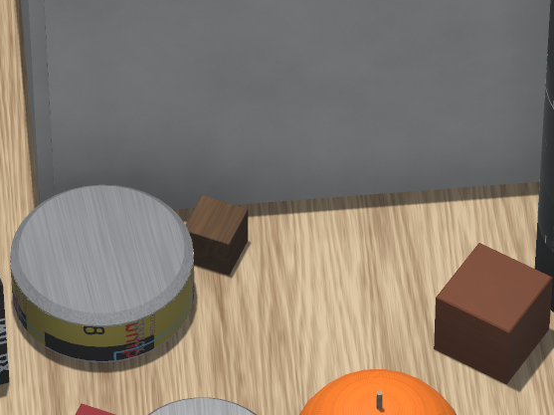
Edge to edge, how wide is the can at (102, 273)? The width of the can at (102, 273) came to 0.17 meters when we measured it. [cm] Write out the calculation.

Actual size = 17.0 cm, as given
There's nothing to calculate: the width is 17.0 cm.
